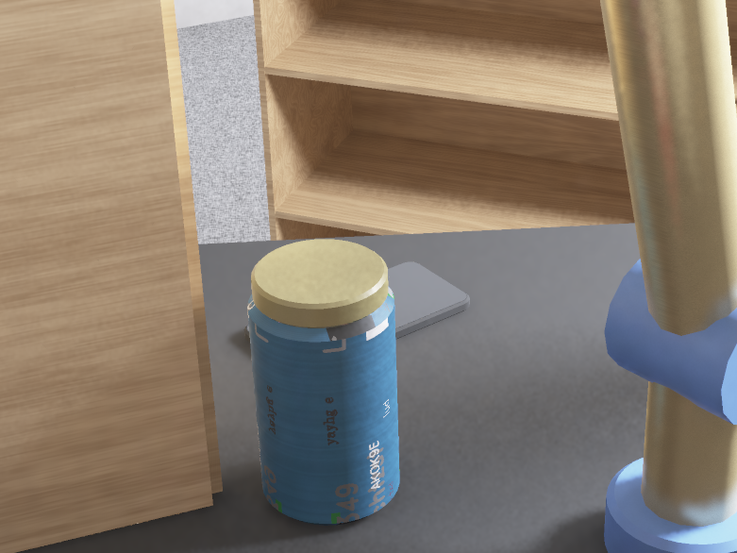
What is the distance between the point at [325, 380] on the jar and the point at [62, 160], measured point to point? 18 cm
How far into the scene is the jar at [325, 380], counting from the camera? 84 cm
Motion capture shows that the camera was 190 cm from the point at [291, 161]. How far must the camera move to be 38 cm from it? 152 cm
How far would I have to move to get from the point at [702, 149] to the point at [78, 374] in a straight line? 34 cm
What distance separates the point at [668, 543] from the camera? 80 cm
